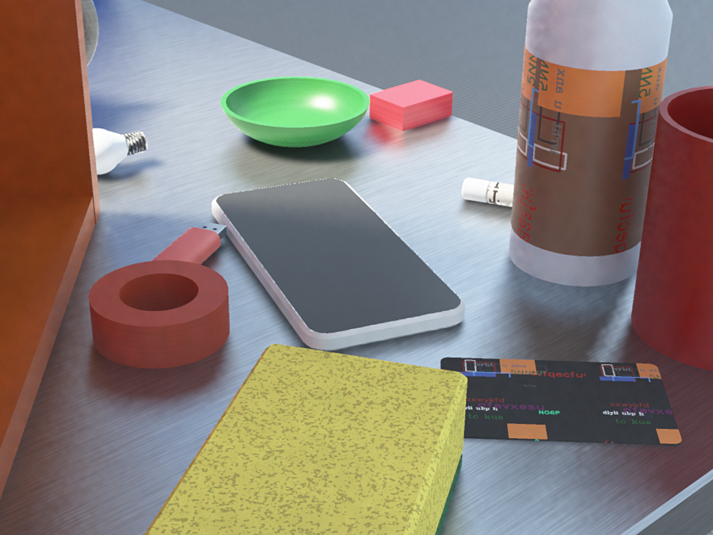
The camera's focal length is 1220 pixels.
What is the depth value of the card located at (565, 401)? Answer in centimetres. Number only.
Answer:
46
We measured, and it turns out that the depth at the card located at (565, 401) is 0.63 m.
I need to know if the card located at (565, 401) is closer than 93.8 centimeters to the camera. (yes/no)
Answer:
Yes.
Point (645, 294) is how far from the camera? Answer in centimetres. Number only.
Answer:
68
